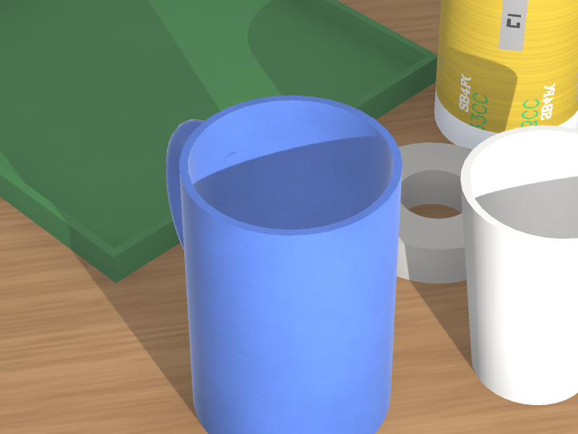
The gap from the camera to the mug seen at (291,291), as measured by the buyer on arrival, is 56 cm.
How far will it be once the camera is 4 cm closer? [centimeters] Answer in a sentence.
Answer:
That would be 52 cm.
